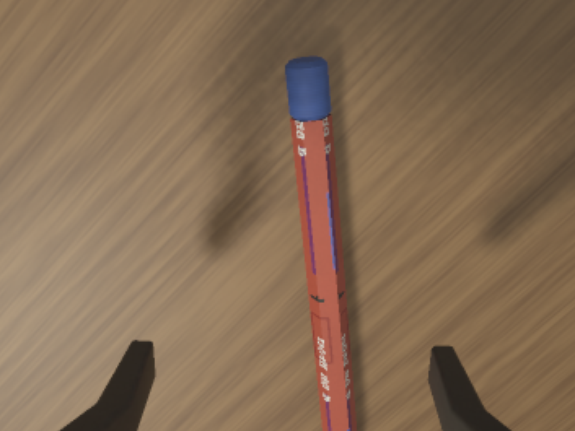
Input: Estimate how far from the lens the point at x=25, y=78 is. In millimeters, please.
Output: In camera coordinates, the point at x=25, y=78 has a depth of 144 millimeters.
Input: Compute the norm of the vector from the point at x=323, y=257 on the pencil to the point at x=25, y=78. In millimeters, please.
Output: A string stretched from the point at x=323, y=257 on the pencil to the point at x=25, y=78 would measure 75 millimeters.
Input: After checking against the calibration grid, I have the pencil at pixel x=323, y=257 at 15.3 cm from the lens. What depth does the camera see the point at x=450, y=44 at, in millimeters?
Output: Relative to the camera, the point at x=450, y=44 sits at a depth of 144 millimeters.
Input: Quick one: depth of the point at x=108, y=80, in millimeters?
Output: The camera is separated from the point at x=108, y=80 by 145 millimeters.
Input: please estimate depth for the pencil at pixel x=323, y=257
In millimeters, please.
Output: The pencil at pixel x=323, y=257 is at a depth of 153 millimeters.
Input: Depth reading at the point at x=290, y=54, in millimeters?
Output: The distance between the lens and the point at x=290, y=54 is 143 millimeters.
